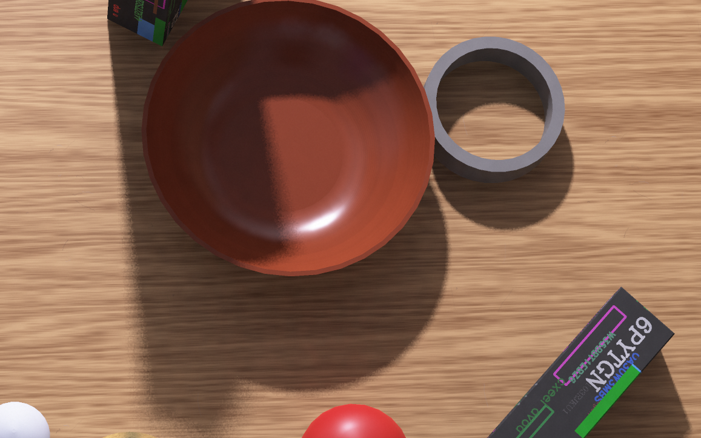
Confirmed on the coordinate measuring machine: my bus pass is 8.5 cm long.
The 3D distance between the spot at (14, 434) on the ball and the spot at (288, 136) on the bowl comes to 27 cm.
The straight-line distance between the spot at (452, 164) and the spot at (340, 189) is 7 cm.
